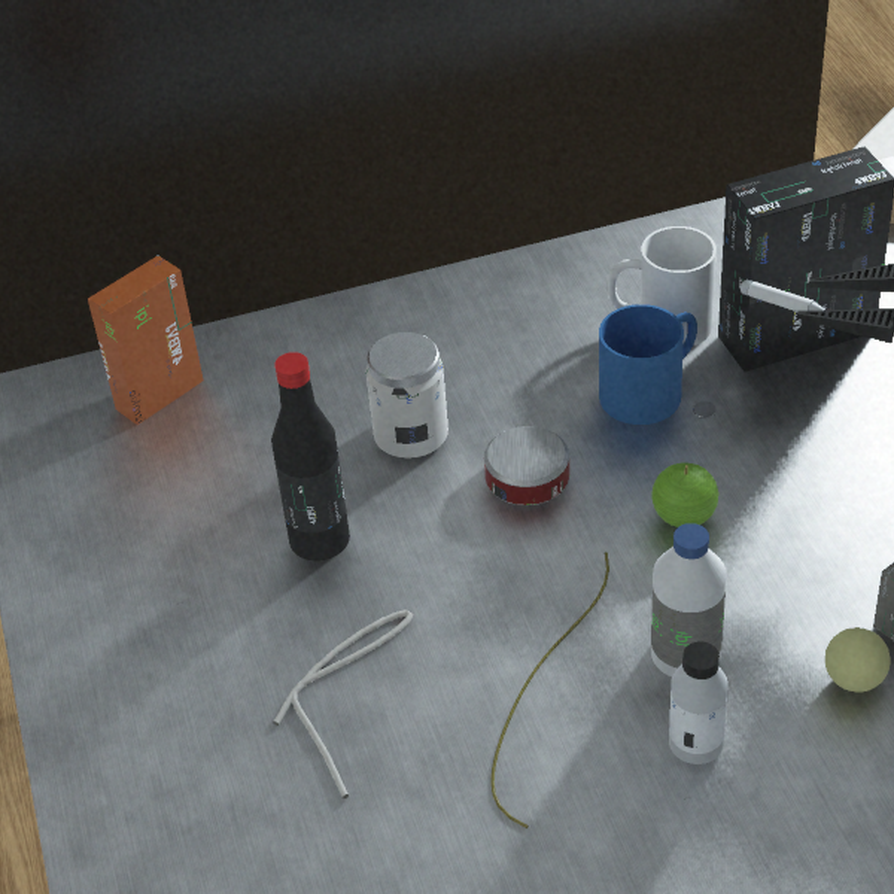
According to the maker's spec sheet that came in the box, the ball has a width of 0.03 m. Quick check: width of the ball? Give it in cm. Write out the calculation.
Real size = 3.0 cm, as given
No estimate is needed, so the answer is 3.0 cm.
